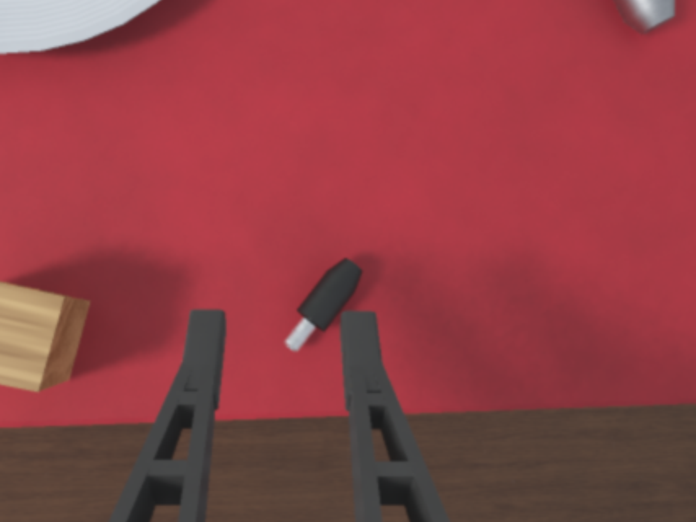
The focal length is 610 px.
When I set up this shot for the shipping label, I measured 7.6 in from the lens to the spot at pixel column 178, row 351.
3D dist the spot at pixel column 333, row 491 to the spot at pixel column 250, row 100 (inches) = 27.7
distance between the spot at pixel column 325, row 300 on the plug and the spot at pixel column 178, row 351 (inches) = 2
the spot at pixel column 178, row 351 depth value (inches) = 7.6
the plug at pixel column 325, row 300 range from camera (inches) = 7.6
